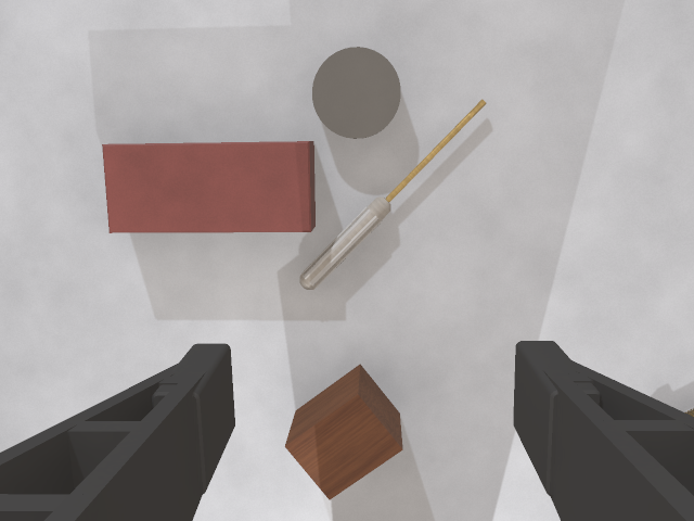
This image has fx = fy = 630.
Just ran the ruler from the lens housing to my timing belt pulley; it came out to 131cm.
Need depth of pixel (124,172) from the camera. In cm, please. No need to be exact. 34
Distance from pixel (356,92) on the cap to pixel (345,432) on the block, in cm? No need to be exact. 18
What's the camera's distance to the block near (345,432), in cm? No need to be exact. 34
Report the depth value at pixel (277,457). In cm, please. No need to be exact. 39
